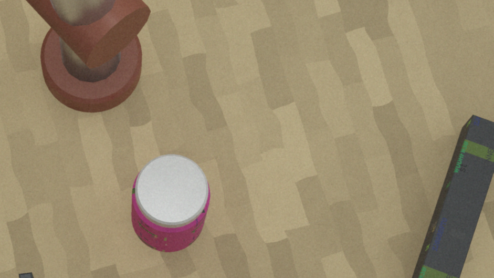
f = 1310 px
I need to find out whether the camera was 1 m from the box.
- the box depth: 1.232 m
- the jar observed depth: 1.165 m
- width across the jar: 0.069 m
